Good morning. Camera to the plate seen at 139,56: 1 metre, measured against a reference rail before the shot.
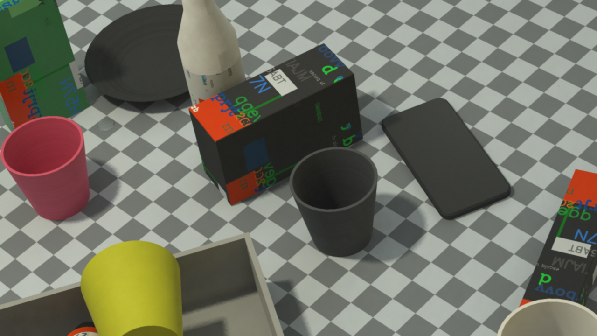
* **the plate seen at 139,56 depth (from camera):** 1 metre
